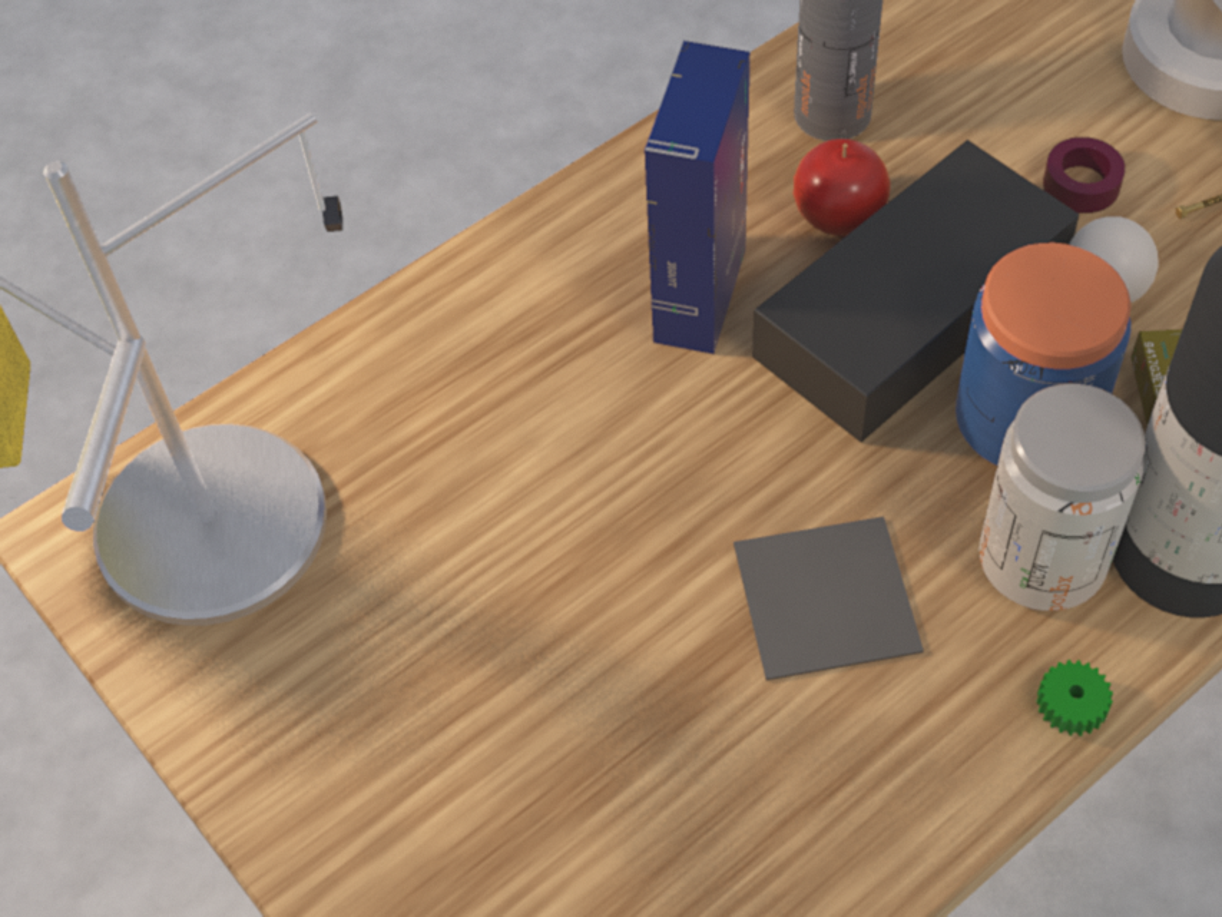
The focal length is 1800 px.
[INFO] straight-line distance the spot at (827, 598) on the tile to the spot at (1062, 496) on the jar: 0.162 meters.
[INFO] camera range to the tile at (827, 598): 1.023 meters.
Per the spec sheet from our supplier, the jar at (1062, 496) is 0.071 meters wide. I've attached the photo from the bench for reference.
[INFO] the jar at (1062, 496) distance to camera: 0.926 meters.
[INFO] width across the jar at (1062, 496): 0.071 meters.
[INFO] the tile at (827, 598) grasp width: 0.09 meters.
